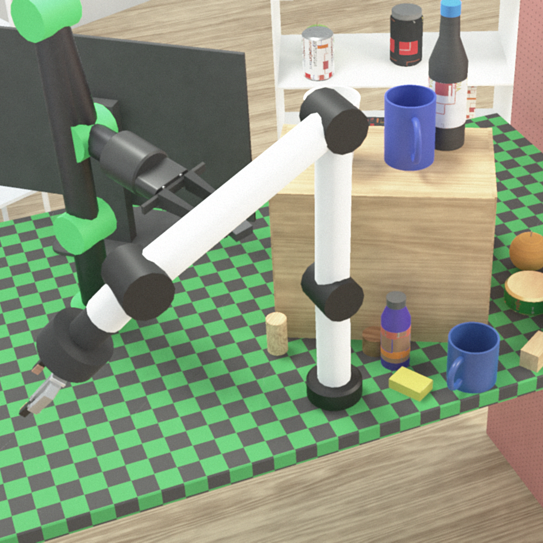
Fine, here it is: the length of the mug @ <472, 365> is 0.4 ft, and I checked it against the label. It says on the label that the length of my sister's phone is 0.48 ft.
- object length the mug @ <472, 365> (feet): 0.4
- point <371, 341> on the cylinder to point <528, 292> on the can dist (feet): 1.1
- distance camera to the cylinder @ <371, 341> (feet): 6.8
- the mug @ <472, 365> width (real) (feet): 0.3
